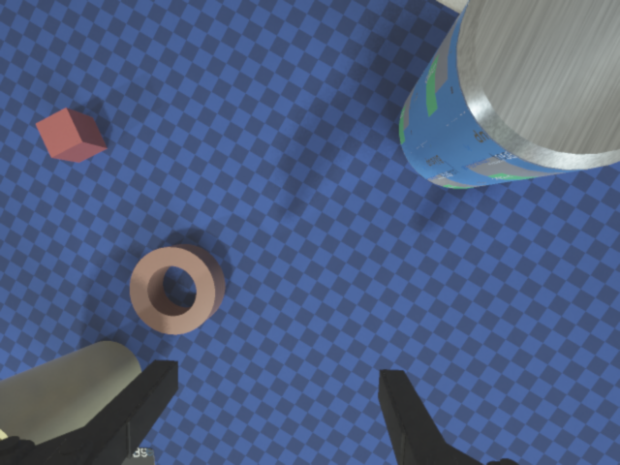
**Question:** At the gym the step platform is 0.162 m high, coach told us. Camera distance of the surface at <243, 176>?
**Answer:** Around 0.222 m

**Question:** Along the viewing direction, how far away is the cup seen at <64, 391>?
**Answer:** Around 0.175 m

